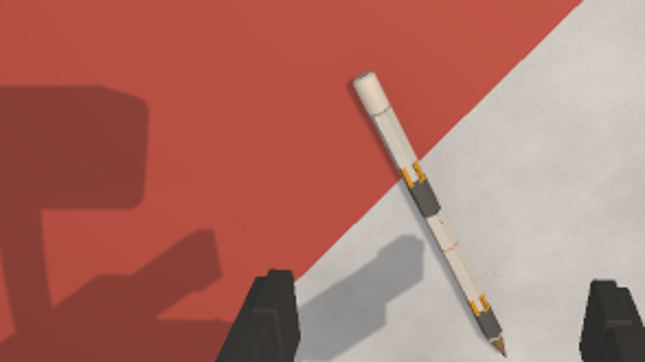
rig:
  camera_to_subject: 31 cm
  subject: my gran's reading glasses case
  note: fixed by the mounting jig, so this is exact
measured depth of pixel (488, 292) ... 26 cm.
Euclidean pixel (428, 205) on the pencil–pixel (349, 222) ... 4 cm.
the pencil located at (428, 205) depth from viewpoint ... 23 cm.
